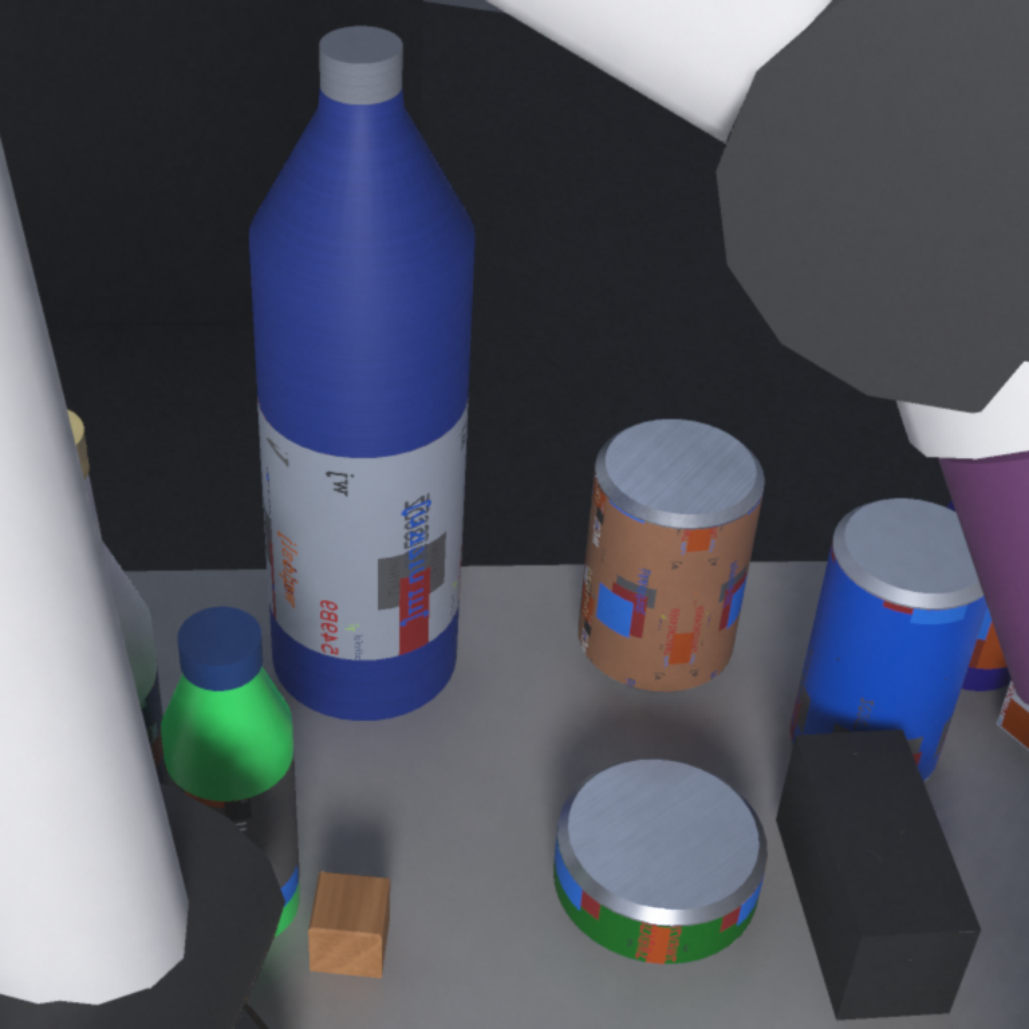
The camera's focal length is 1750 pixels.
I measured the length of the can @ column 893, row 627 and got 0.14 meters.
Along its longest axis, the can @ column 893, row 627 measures 0.14 meters.
